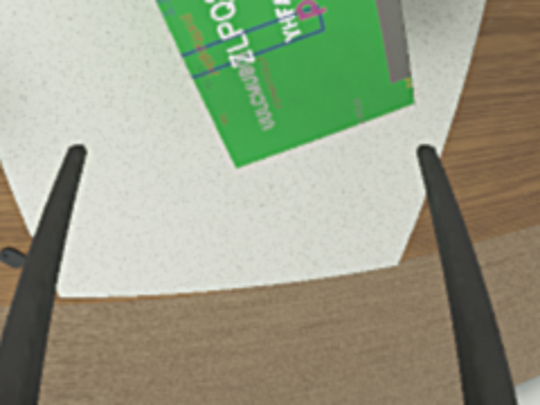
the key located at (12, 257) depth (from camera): 12.8 inches
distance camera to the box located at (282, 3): 5.7 inches
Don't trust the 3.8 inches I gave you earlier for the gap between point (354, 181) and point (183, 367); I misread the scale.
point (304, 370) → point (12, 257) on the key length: 89 inches
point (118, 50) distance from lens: 8.8 inches
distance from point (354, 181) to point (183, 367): 79.6 inches
